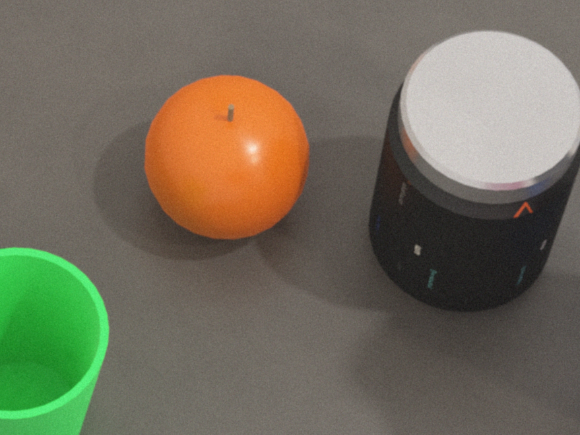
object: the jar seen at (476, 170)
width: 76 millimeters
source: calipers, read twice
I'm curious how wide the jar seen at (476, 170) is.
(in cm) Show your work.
Real size ≈ 7.6 cm (as stated)
There's nothing to calculate: the width is 7.6 cm.
